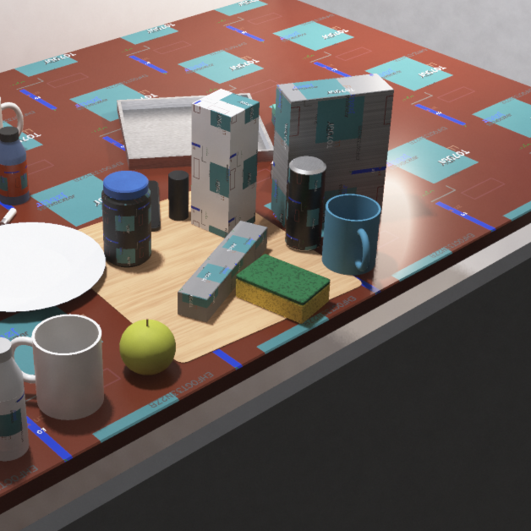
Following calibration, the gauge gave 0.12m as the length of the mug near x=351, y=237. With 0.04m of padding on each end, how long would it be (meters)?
0.2m.

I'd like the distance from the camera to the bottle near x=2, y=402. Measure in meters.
1.3m.

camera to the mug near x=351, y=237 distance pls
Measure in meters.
1.65m.

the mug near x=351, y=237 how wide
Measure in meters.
0.08m.

